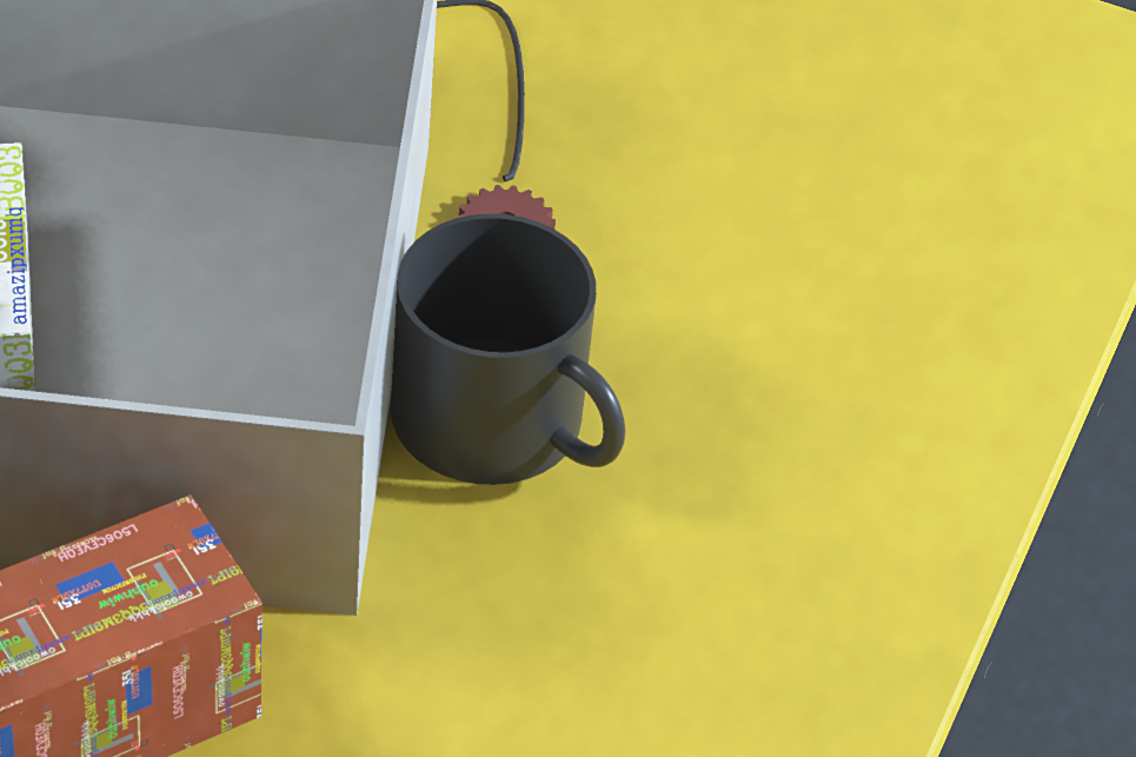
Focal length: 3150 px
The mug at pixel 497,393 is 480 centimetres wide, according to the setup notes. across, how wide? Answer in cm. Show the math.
480 centimetres can't be right, so I'll go by the picture.
Distance from the camera ≈ 140.4 cm
Endpoints: (394, 366), (591, 331)
Size in pixels = √((591 - 394)² + (366 - 331)²) = 200 px
Actual size = distance from the camera × size in pixels / focal length = 140.4 × 200 / 3150 = 8.9 cm
